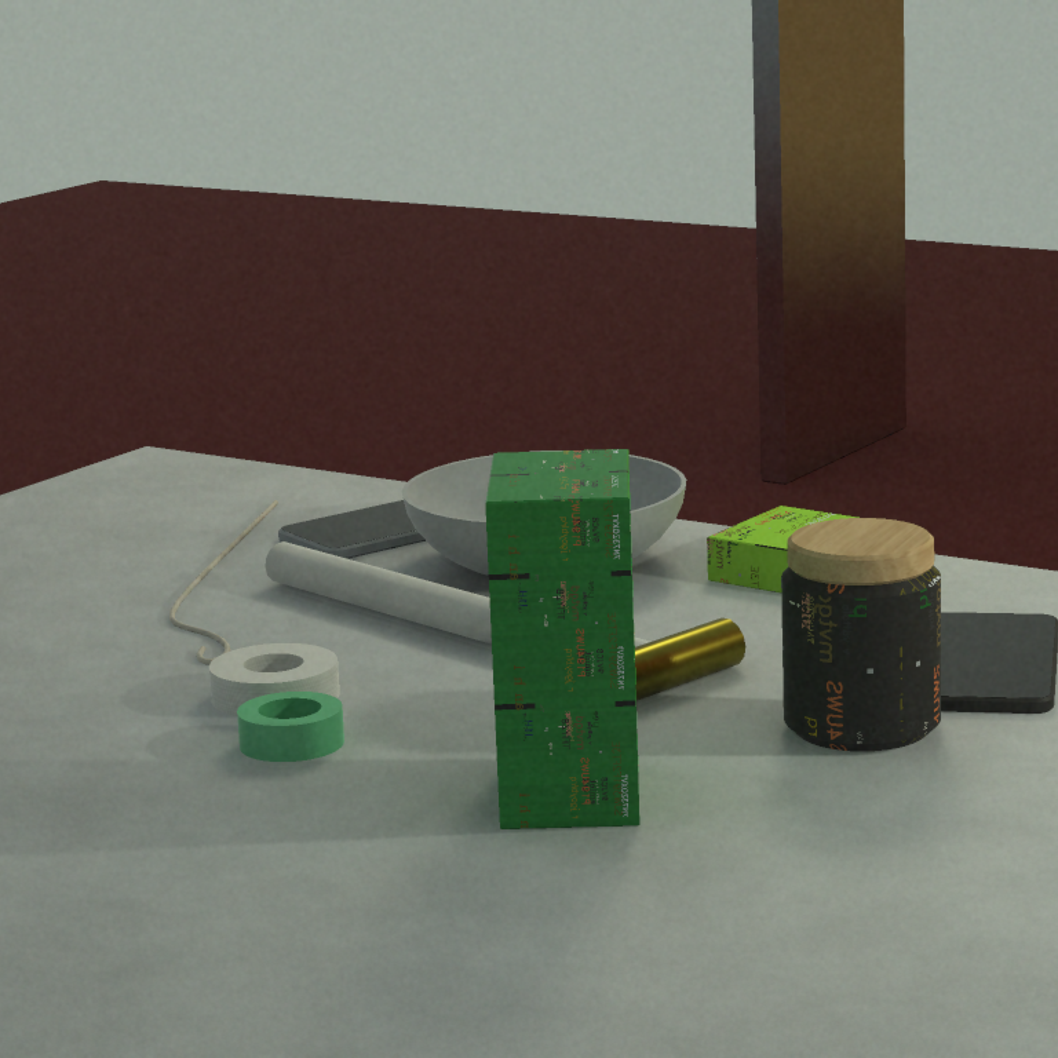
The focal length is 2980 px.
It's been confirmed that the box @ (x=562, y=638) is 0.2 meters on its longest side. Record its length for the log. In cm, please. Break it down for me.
Physical span = 20.0 cm (from the question)
There's nothing to calculate: the length is 20.0 cm.
